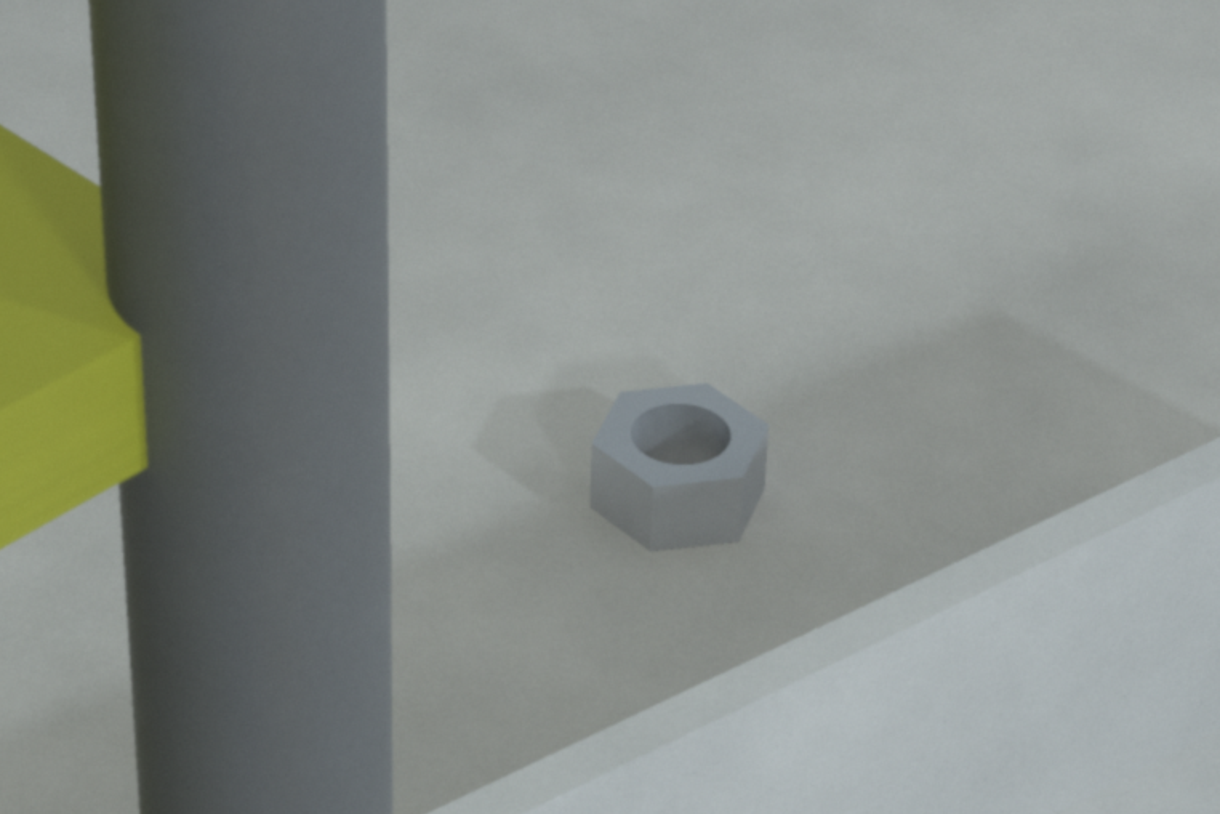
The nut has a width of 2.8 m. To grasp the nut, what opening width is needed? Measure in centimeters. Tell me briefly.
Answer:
Roughly 2.8cm. The 2.8 m figure must have the wrong number or unit.
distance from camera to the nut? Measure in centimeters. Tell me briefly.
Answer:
I'd estimate 60.5cm.
